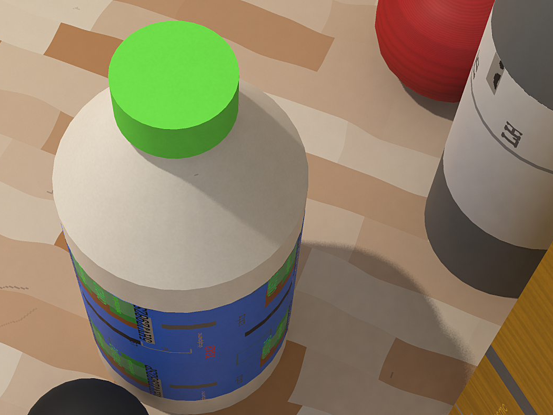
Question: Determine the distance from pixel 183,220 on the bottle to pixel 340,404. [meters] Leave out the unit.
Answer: 0.131

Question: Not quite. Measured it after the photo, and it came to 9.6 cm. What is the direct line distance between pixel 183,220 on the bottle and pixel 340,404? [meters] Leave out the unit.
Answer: 0.096

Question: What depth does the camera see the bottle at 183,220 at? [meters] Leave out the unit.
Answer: 0.196

